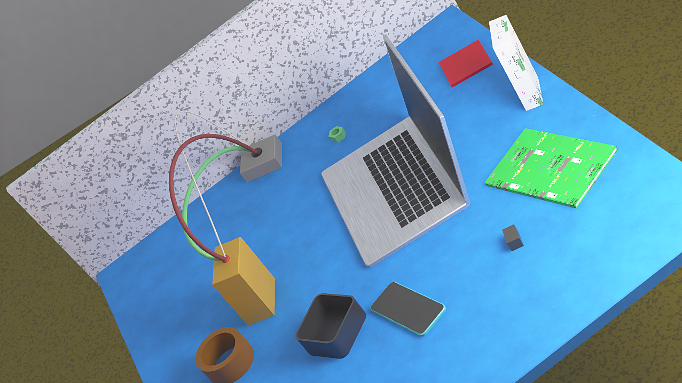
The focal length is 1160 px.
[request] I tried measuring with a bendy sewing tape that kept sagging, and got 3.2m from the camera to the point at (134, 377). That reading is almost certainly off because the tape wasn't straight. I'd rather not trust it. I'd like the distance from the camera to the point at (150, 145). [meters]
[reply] 2.6m
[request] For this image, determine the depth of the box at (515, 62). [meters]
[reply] 2.2m
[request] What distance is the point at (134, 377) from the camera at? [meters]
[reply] 3.5m
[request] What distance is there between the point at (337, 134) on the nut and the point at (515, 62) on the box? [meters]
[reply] 0.5m
